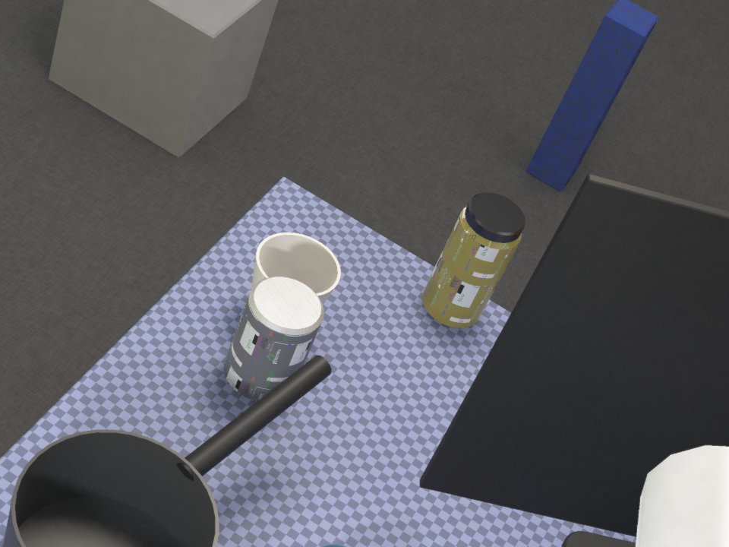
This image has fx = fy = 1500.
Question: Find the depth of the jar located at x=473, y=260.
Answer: 154.6 cm

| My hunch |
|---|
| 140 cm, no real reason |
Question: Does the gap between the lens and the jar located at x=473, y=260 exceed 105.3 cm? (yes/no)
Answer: yes

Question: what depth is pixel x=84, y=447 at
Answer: 126.9 cm

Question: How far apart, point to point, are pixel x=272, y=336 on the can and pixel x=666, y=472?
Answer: 50.8 cm

